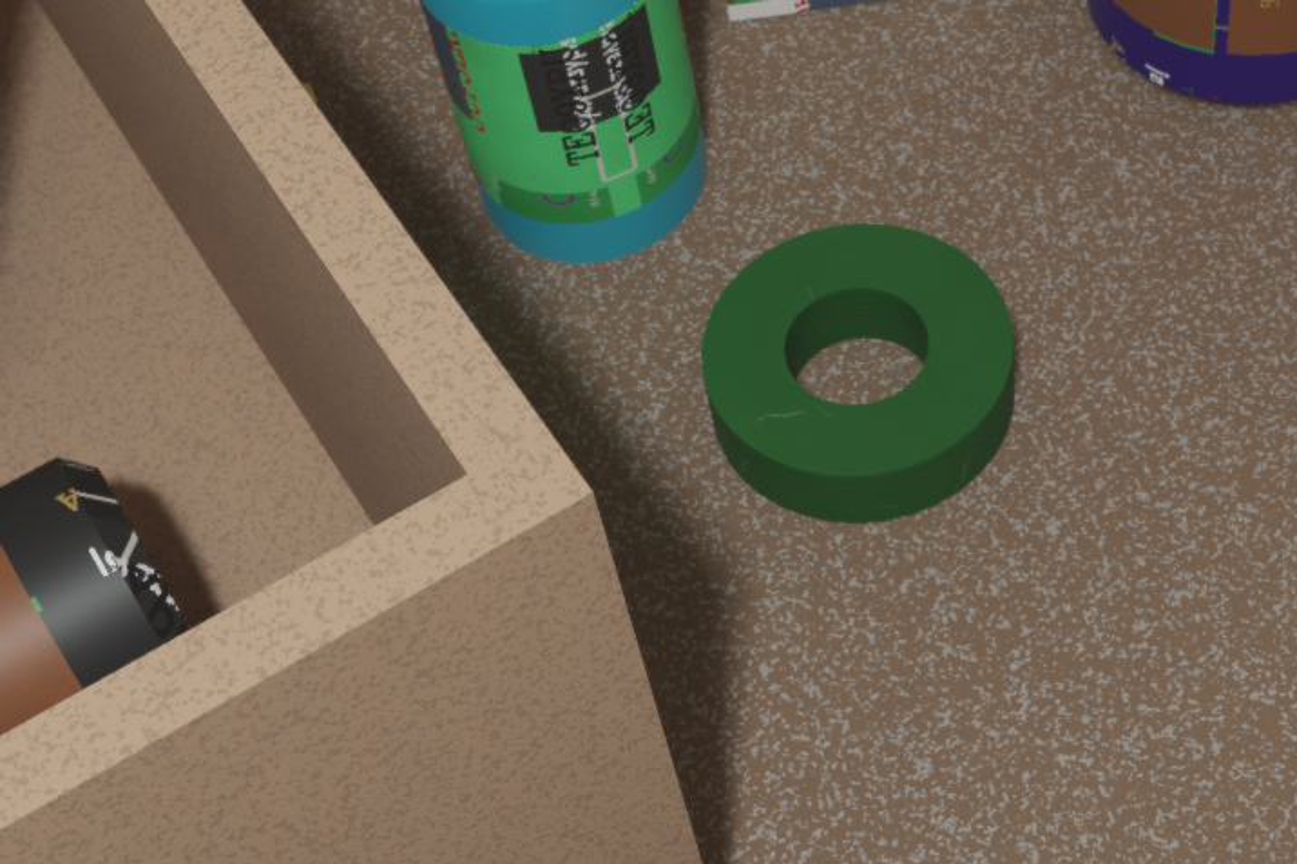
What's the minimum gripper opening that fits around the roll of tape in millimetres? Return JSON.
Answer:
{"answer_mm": 67}
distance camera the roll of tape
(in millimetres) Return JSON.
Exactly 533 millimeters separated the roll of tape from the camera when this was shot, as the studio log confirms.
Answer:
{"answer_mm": 533}
